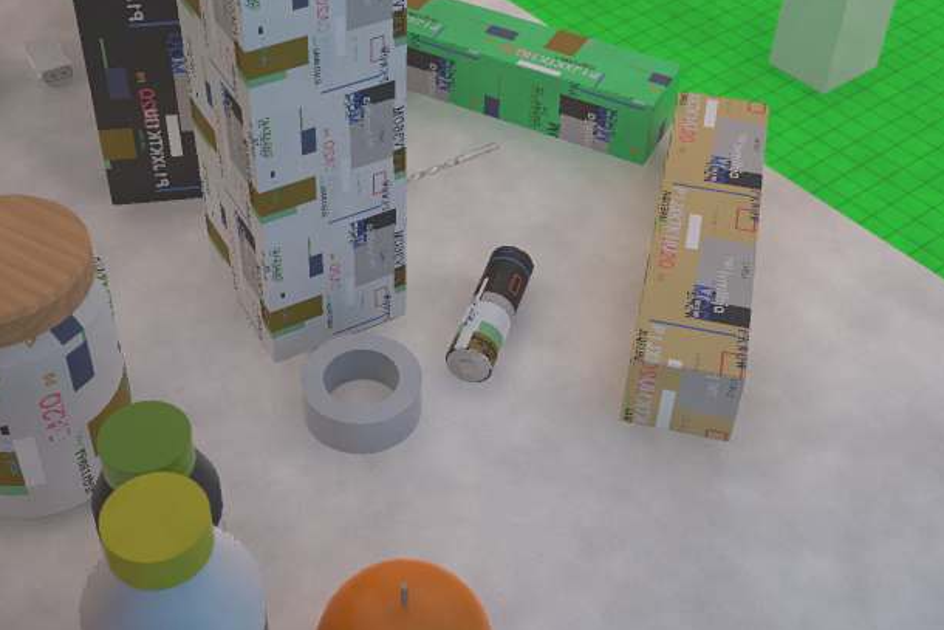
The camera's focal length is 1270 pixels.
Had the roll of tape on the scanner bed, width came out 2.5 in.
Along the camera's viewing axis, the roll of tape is 28 in out.
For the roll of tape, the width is 2.5 in.
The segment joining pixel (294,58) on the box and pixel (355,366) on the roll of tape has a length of 7.5 in.
